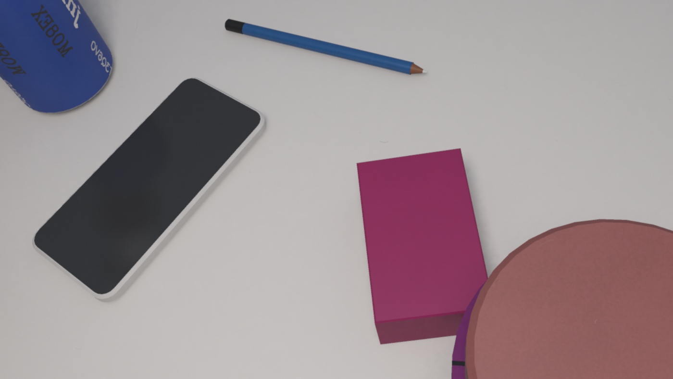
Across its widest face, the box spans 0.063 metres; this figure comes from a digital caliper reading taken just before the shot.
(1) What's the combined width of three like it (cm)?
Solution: 18.9
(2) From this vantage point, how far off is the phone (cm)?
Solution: 45.1
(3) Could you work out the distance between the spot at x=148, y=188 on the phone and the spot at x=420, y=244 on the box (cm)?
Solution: 19.5
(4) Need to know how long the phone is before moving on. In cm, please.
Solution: 16.6
